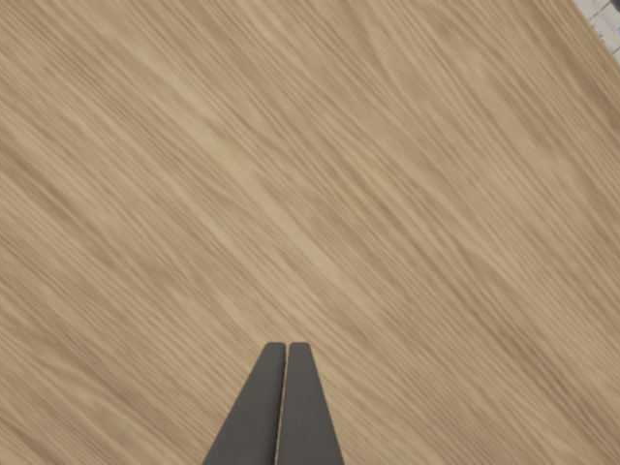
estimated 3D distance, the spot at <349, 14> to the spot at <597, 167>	126 mm
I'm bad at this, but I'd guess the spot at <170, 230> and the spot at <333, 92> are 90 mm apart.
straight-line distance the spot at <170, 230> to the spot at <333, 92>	95 mm
